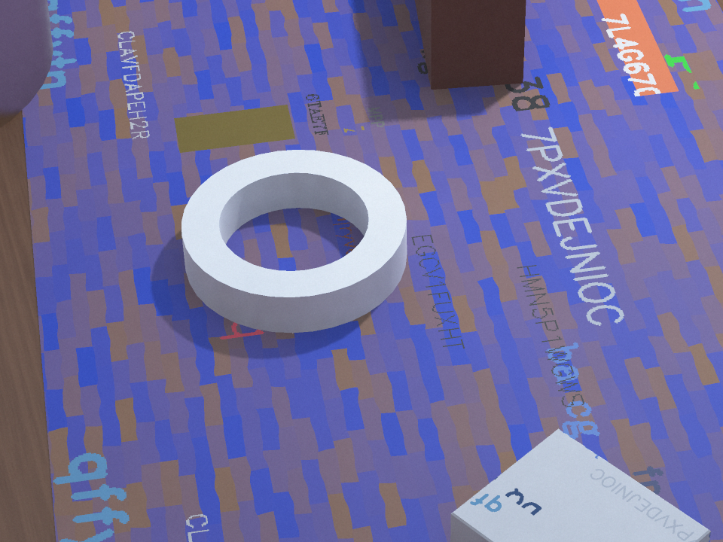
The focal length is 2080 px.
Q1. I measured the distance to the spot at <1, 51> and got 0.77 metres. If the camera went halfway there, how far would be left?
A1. That comes to 0.385 metres.

